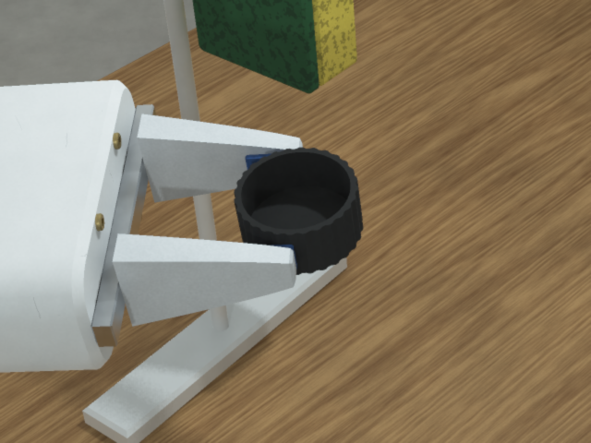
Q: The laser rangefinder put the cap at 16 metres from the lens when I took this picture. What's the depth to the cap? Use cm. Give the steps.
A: 16 metres can't be right, so I'll go by the picture.
Actual size ≈ 3.6 cm
Endpoints: (238, 219), (360, 203)
Apparent size = √((360 - 238)² + (219 - 203)²) = 123 px
Focal length ≈ 1470 px
Depth = focal length · actual size / apparent size = 1470 · 3.6 / 123 = 43.0 cm
